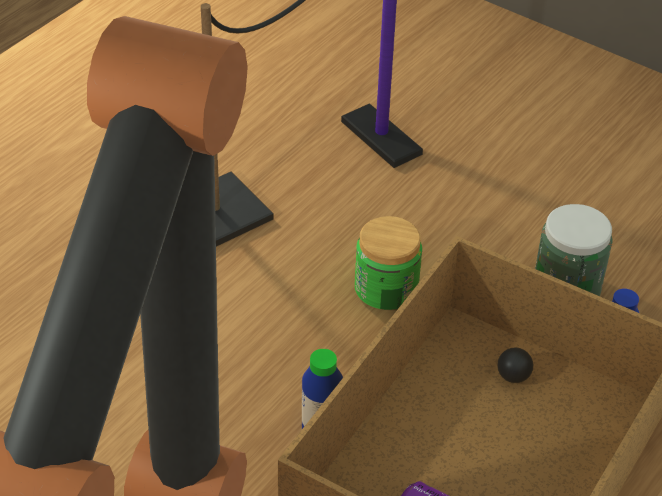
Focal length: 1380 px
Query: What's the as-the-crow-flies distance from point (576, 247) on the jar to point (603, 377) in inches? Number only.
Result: 6.4
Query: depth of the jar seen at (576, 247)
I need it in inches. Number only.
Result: 66.3
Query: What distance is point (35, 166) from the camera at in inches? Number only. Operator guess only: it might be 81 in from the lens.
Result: 76.5
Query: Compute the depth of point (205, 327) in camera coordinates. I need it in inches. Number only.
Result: 47
